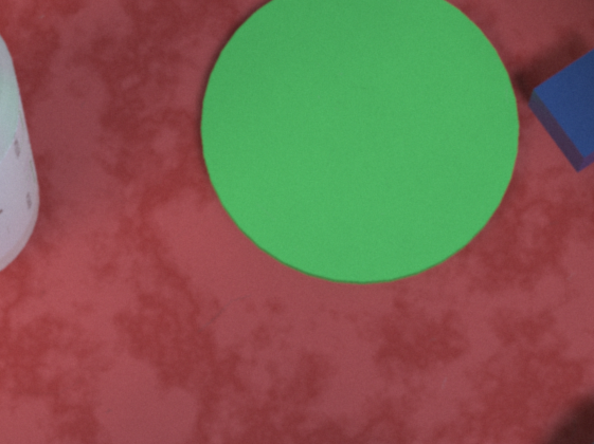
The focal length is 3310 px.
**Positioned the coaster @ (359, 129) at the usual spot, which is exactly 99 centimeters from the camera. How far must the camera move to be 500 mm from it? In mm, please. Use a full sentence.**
That comes to 490 mm.

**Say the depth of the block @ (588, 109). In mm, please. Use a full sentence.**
The block @ (588, 109) sits 978 mm from the camera.

